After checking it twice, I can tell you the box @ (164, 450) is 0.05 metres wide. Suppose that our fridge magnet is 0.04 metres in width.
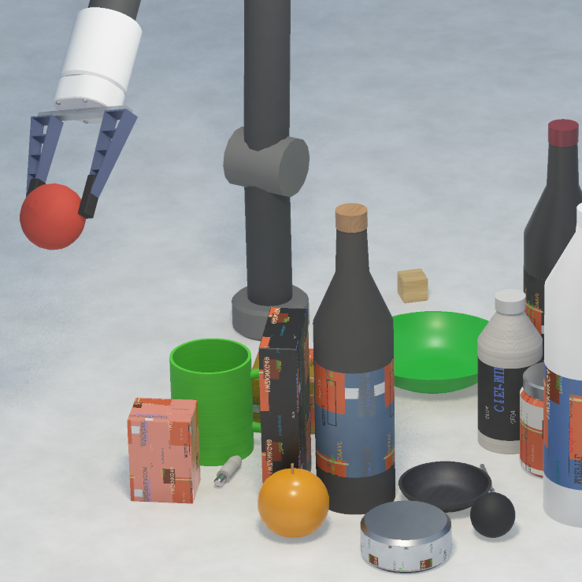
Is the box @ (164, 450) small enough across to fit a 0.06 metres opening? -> Yes
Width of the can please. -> Around 0.06 metres
